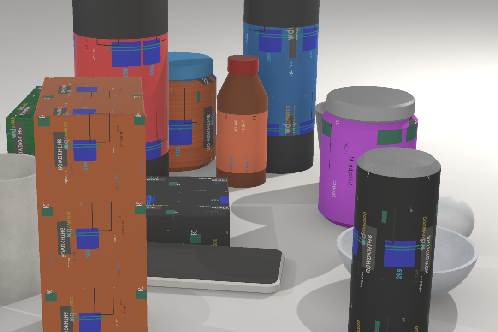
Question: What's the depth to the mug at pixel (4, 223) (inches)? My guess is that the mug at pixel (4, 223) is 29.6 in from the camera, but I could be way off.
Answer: 29.8 in

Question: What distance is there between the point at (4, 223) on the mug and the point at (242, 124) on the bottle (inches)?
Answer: 12.5 in

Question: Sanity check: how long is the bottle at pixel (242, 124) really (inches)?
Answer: 5.1 in

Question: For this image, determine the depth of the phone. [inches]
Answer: 32.2 in

